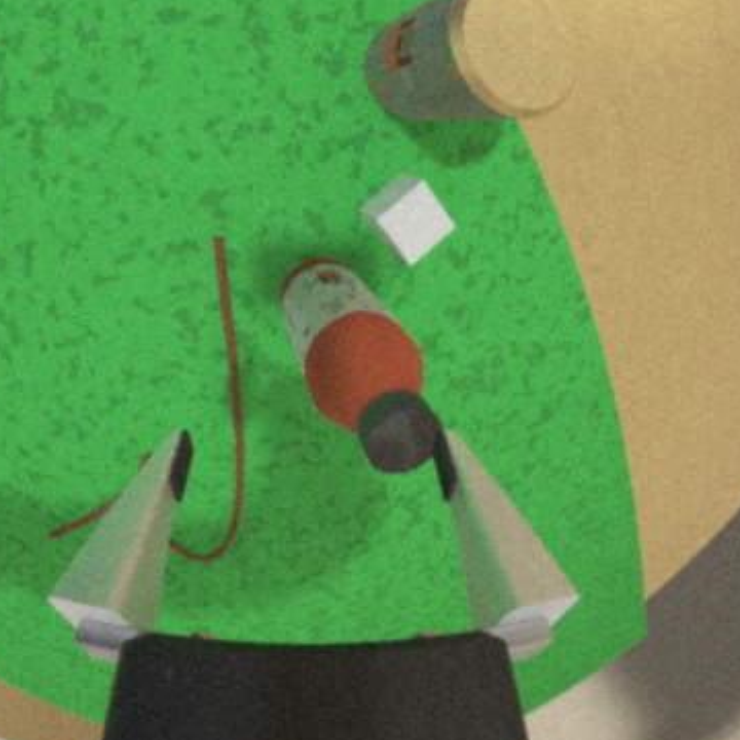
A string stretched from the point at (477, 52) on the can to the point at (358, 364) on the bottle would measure 13.1 cm.
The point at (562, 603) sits 7.9 cm from the camera.
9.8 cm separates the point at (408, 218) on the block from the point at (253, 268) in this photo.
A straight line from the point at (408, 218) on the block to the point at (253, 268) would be 9.8 cm long.
